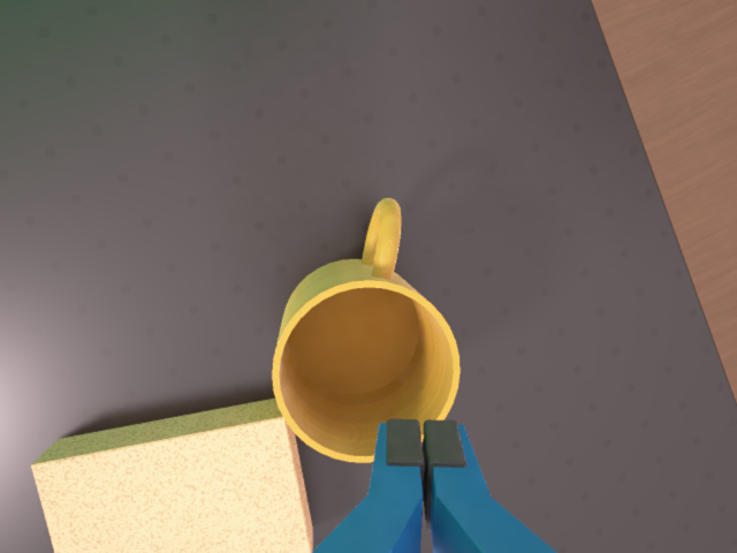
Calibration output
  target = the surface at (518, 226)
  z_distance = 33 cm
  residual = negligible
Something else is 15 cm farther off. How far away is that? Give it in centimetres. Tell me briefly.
That would be 48 cm.
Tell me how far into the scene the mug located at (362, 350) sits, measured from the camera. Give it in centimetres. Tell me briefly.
33 cm from the camera.
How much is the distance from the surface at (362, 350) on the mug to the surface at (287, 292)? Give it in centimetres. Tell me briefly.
It comes to 6 cm.
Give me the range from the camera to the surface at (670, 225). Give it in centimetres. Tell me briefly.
Depth: 34 cm.
